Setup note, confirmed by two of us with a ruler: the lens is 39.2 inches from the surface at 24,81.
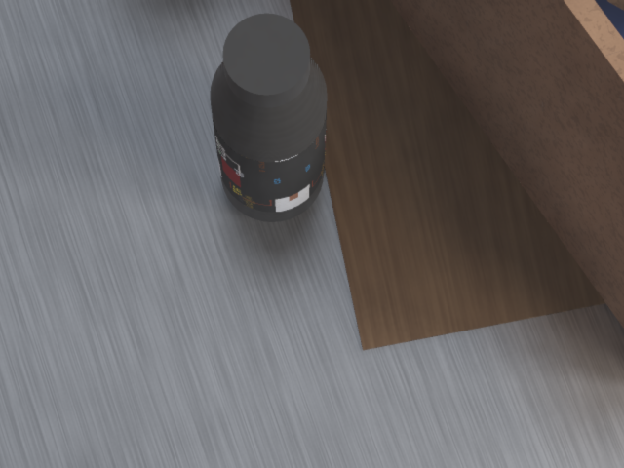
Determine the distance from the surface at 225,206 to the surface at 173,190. I get 1.2 inches.
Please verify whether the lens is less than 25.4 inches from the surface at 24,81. Nope.
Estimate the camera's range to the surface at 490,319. It's 37.7 inches away.
